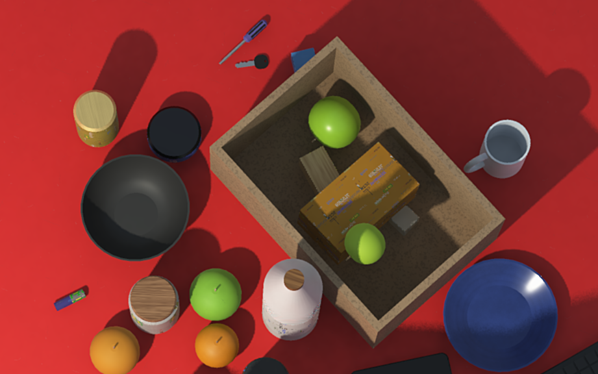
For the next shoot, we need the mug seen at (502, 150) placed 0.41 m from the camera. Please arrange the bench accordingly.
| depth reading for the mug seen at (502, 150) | 5.06 m |
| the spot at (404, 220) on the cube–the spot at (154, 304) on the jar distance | 0.42 m |
